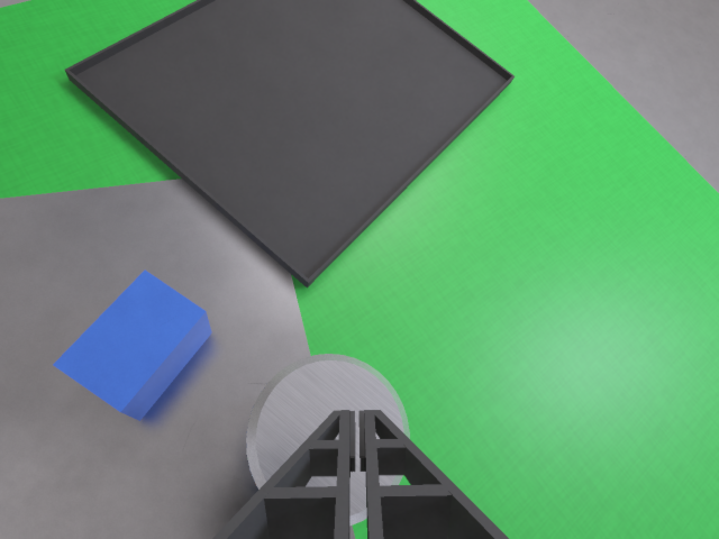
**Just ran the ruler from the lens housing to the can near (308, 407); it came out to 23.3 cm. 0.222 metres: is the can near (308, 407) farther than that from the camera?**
yep

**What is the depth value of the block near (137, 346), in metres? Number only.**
0.293

